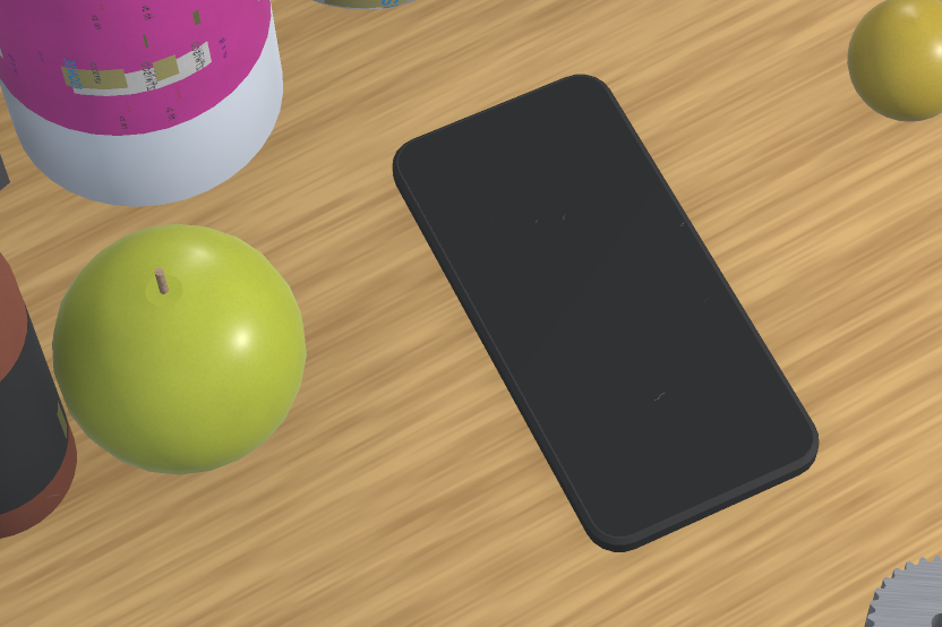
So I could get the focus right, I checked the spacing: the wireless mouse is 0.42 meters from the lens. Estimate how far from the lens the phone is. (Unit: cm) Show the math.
Real size ≈ 7.6 cm
Endpoints: (496, 366), (708, 251)
Size in pixels = √((708 - 496)² + (366 - 251)²) = 241 px
Focal length ≈ 2560 px
Distance from the camera = focal length × real size / size in pixels = 2560 × 7.6 / 241 = 80.7 cm
